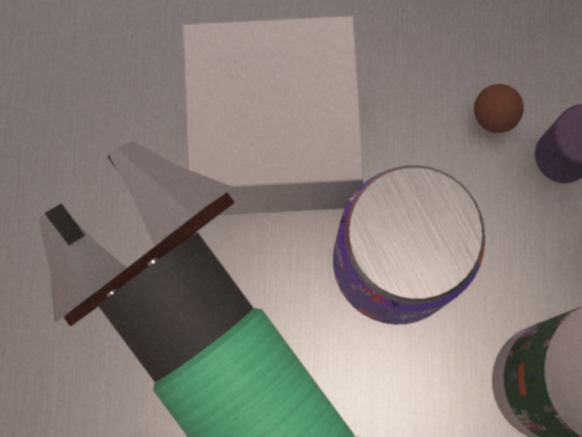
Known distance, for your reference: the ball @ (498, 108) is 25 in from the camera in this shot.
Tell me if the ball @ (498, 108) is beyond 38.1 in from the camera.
no
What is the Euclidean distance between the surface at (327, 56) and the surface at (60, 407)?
approximately 10 in
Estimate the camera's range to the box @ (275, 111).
approximately 22.9 in
